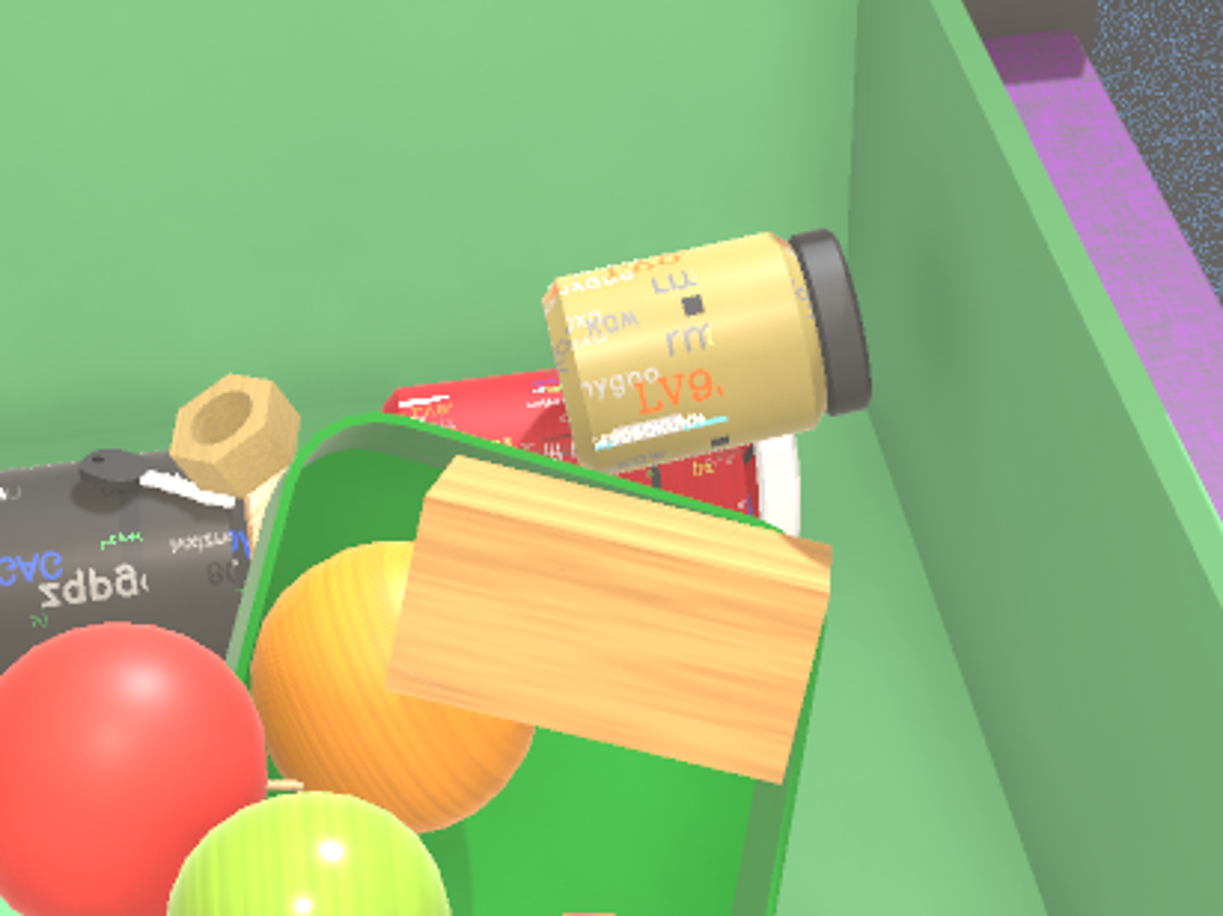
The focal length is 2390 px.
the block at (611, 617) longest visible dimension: 3.9 inches
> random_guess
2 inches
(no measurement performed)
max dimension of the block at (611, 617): 3.9 inches
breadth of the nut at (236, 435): 1.4 inches
